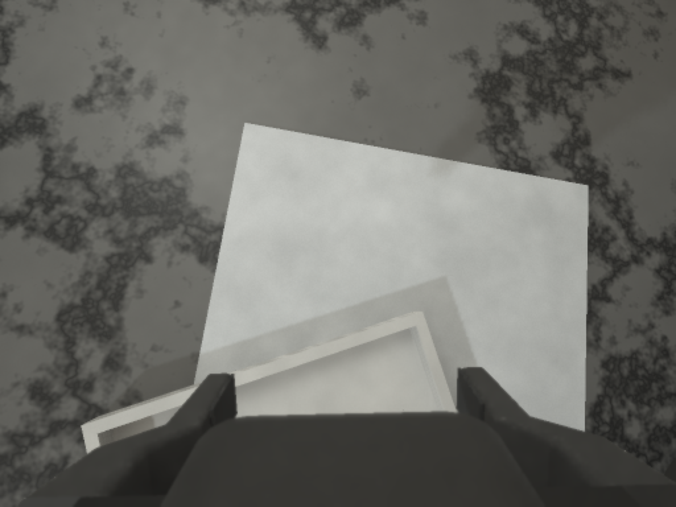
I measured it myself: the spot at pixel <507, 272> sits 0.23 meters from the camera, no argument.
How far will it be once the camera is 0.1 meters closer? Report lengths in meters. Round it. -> 0.13 meters
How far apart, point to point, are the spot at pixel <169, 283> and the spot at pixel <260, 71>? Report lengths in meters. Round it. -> 0.14 meters
